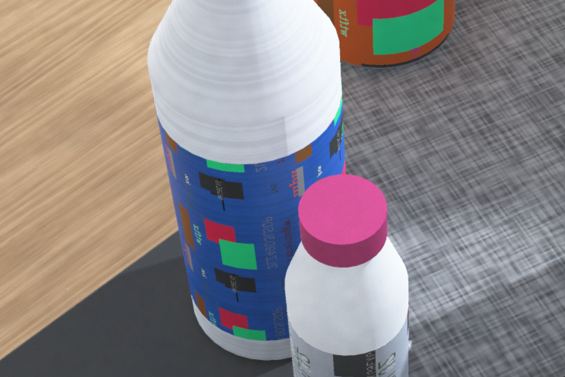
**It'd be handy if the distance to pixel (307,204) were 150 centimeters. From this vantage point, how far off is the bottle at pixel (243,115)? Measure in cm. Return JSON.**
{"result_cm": 51.7}

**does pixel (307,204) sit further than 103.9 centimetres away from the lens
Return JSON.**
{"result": false}

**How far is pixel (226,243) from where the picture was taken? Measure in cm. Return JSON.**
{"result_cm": 57.5}

